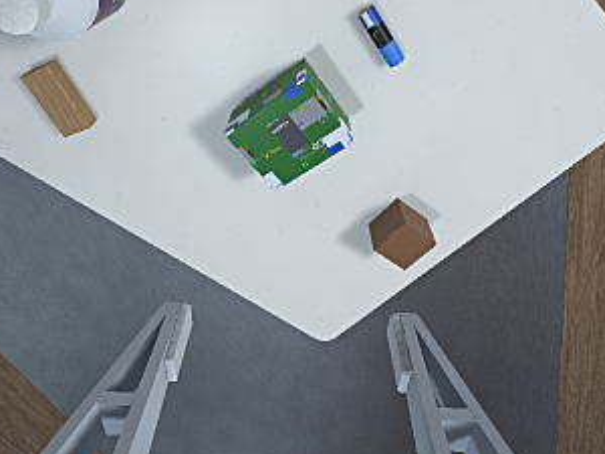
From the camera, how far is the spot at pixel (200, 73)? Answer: Estimated at 36.9 centimeters.
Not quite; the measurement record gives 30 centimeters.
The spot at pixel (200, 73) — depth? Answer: The depth is 30 centimeters.
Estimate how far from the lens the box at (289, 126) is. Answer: The camera is 28.1 centimeters from the box at (289, 126).
